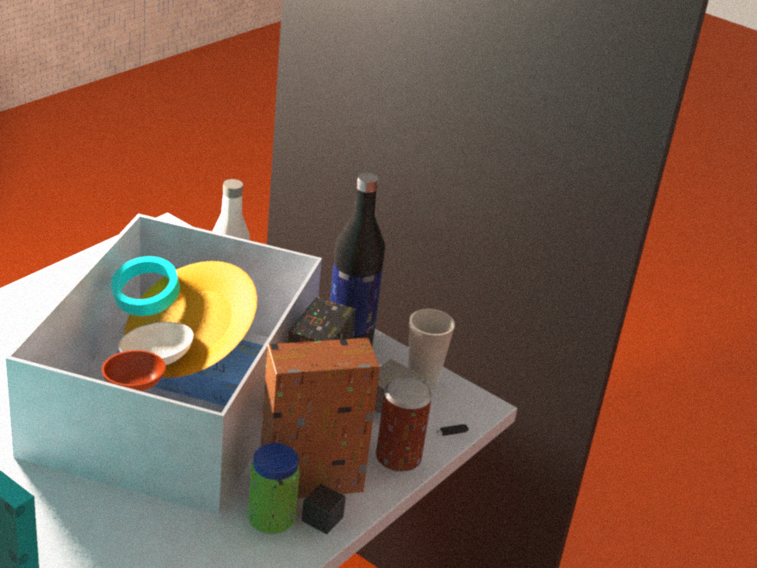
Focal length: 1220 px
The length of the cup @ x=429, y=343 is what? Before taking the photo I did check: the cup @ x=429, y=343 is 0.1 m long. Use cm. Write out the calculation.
Actual size = 10.0 cm (given)
So the length is 10.0 cm.
